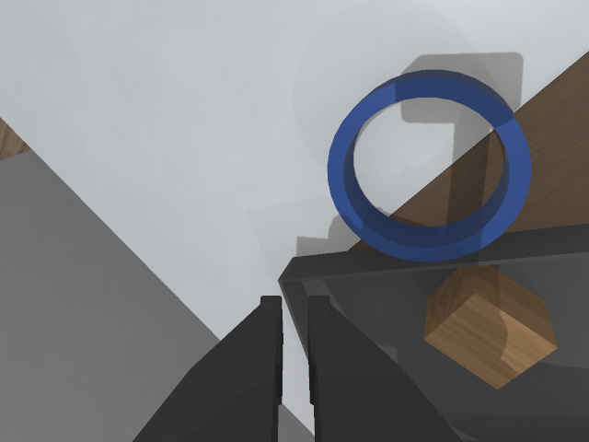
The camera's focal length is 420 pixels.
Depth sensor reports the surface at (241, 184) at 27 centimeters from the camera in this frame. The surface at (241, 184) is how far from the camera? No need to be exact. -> 27 centimeters.
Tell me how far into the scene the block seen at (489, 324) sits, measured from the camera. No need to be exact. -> 21 centimeters.
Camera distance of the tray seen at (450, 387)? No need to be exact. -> 28 centimeters.
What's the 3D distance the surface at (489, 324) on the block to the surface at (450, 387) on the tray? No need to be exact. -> 9 centimeters.
